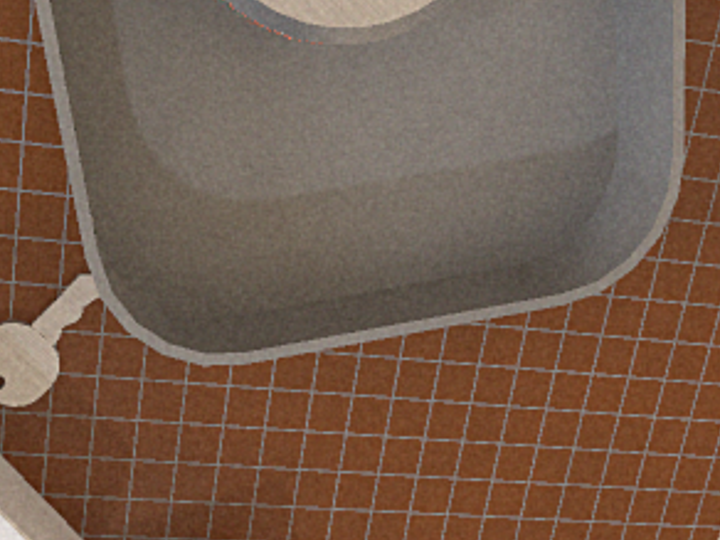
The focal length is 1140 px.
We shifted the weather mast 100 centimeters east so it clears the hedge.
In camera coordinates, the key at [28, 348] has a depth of 30 centimeters.
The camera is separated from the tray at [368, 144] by 31 centimeters.
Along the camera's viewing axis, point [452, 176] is 32 centimeters out.
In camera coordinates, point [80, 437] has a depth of 32 centimeters.
